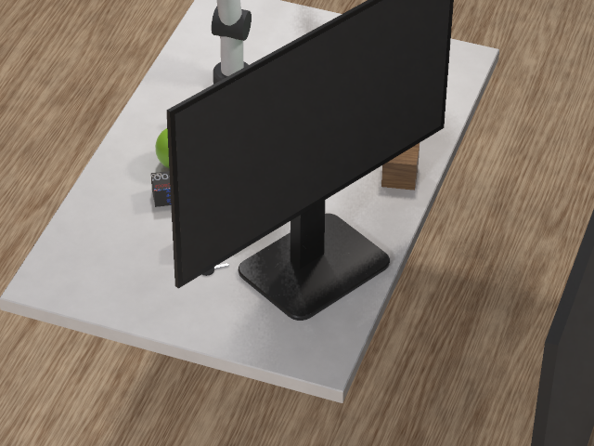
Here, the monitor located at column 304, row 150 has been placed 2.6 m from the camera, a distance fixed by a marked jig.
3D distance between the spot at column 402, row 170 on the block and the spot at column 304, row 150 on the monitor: 0.3 m
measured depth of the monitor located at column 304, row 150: 2.6 m
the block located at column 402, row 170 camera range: 2.9 m
